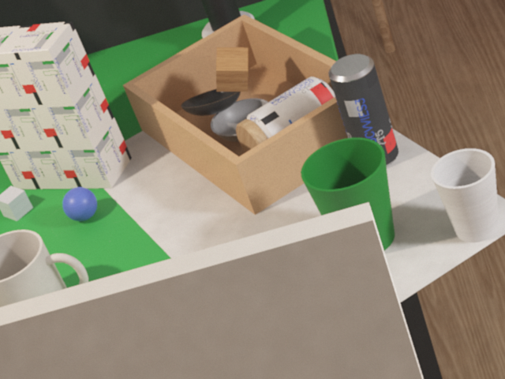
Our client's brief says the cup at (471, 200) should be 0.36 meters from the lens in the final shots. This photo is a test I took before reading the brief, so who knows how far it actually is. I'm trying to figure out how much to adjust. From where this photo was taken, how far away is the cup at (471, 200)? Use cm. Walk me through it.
Physical size ≈ 9.7 cm
Edge pixels: (461, 150), (468, 242)
Size in the image = √((468 - 461)² + (242 - 150)²) = 92 px
Focal length ≈ 1230 px
Distance from the camera = focal length × physical size / size in the image = 1230 × 9.7 / 92 = 129.7 cm
